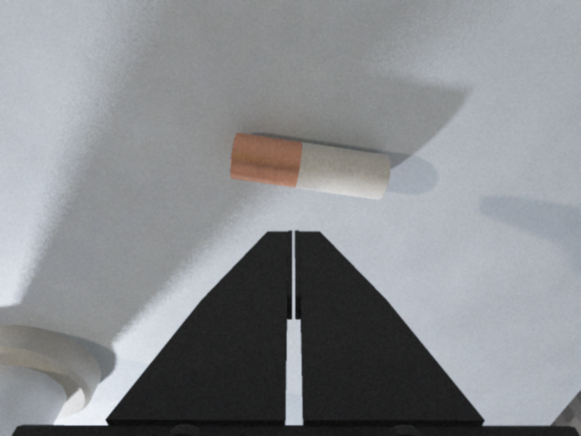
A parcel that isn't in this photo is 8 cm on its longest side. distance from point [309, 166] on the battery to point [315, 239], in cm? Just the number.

5.4

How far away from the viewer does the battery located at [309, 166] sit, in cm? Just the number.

15.6

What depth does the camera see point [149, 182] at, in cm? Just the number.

18.3

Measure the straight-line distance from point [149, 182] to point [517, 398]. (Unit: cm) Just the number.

32.4

